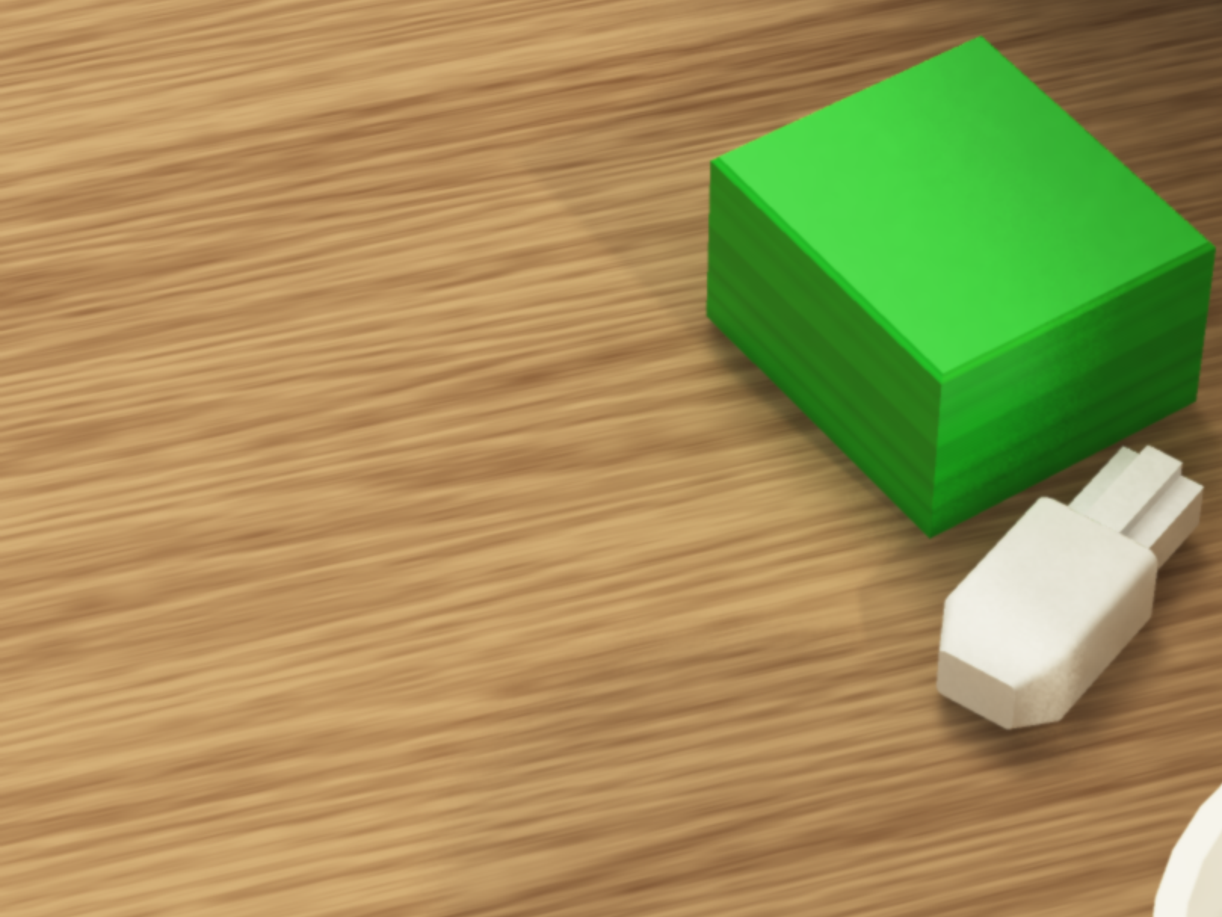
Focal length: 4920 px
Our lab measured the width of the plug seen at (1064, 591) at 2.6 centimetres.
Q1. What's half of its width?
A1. 1.3 centimetres

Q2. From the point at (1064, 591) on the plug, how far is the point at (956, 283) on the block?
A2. around 5.5 centimetres

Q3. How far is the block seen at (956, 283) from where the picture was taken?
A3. around 80 centimetres

